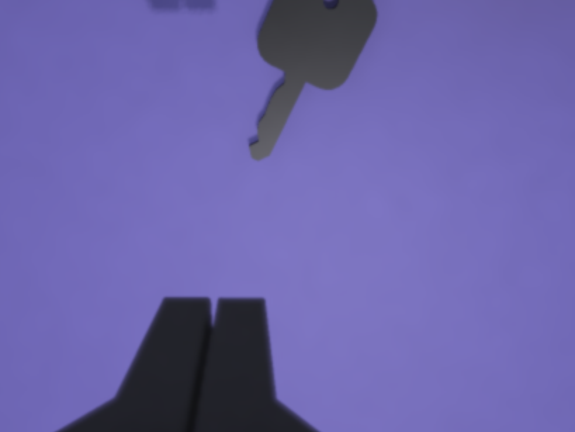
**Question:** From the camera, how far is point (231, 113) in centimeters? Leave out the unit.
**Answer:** 15.5

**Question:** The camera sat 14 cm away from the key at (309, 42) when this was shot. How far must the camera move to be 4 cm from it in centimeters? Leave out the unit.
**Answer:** 10

